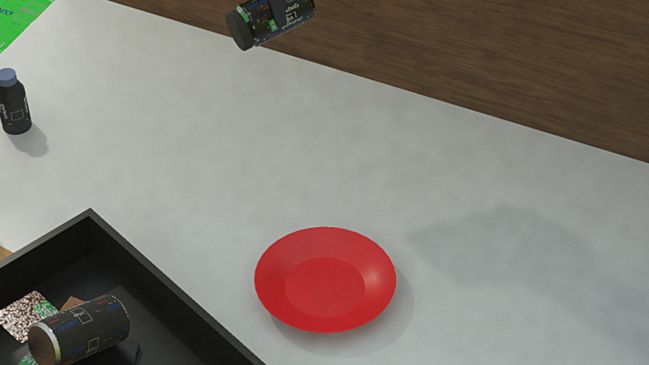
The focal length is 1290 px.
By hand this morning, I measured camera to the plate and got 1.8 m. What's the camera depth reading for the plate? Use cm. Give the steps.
Distance from the camera ≈ 180.0 cm (given)
Answer: 180.0 cm
